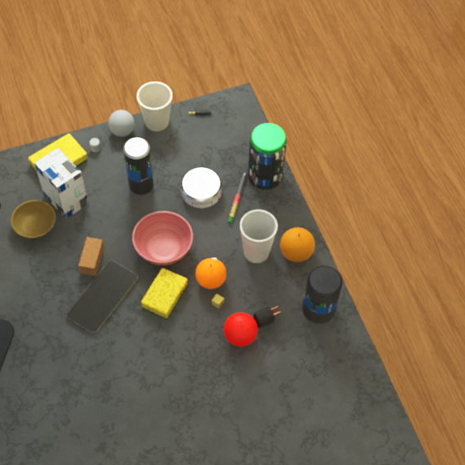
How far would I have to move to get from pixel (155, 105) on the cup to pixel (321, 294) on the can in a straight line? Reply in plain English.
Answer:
roughly 0.63 m
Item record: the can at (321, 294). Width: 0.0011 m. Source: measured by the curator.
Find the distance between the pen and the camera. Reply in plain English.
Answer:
Roughly 1.89 m from the viewpoint.
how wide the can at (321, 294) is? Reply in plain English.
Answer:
It looks closer to 0.06 m, so I'd double-check that 0.0011 m.
